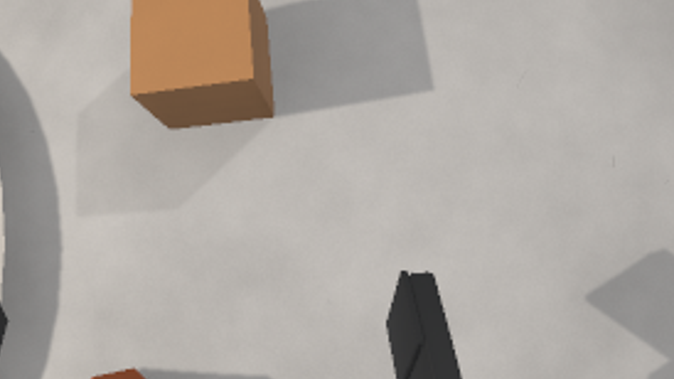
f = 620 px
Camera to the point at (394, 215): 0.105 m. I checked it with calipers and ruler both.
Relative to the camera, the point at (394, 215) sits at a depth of 0.105 m.
